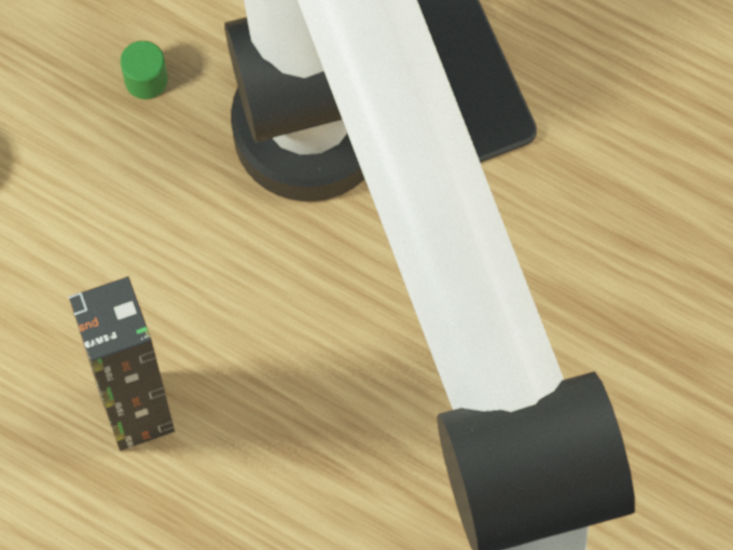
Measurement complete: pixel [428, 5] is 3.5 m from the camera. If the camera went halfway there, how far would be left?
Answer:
1.75 m.
